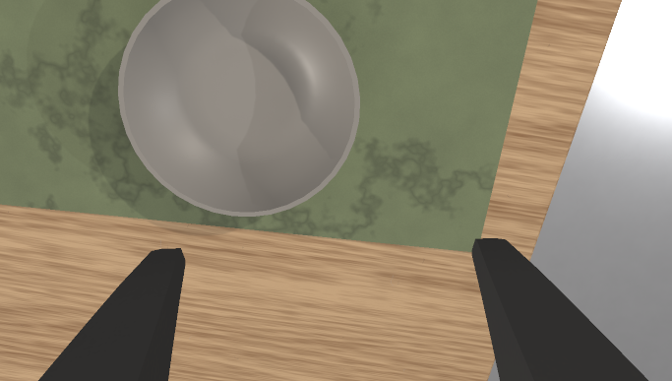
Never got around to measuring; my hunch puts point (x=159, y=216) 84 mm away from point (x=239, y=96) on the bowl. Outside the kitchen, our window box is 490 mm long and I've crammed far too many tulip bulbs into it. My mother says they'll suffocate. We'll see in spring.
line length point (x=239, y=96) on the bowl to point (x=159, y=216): 104 mm
